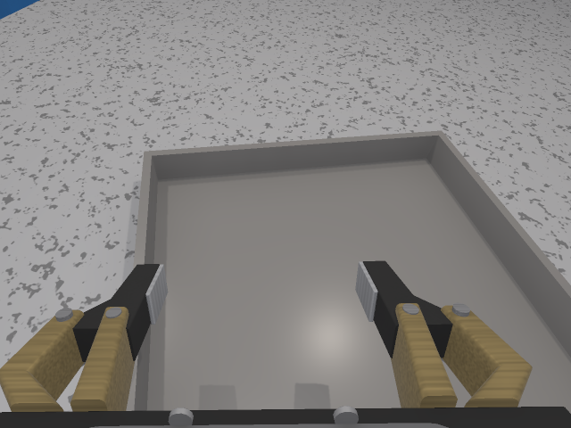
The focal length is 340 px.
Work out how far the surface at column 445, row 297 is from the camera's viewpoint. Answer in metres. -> Looks like 0.2 metres.
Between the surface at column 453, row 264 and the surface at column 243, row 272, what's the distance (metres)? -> I get 0.13 metres.
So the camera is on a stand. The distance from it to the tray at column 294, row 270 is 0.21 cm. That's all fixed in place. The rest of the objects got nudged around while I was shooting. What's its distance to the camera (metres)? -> About 0.21 metres, going by the photo. Is 0.21 cm a typo?
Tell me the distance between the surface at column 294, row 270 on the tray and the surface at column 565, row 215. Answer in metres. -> Just about 0.21 metres.
